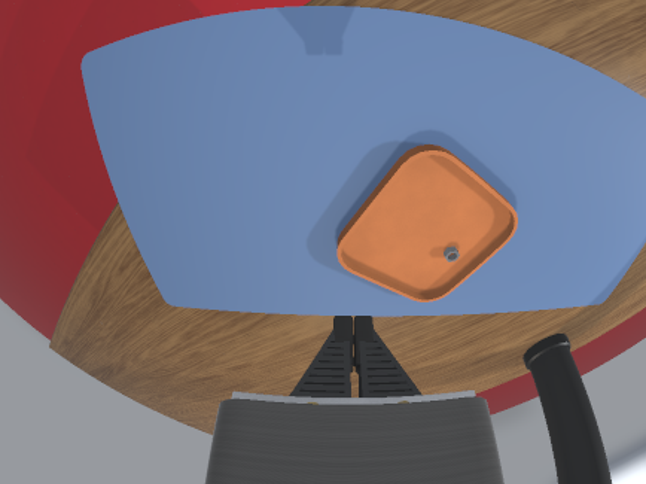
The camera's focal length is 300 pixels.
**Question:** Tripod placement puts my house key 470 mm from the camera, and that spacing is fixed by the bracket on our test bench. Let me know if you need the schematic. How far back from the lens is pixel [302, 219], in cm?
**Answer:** 25

